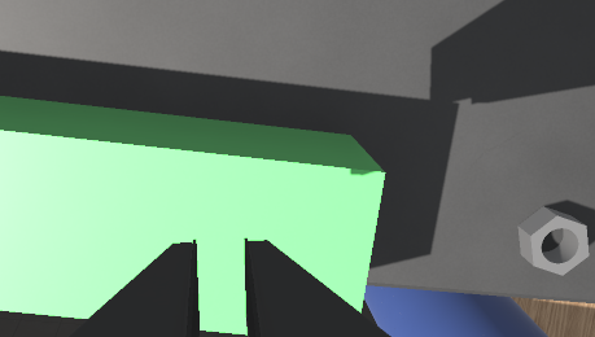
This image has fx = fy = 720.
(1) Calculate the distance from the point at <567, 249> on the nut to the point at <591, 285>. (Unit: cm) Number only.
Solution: 1.8
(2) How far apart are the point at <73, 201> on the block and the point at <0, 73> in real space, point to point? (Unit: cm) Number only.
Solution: 5.2
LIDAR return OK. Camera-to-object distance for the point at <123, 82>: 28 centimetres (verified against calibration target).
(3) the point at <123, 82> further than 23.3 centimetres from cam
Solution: yes
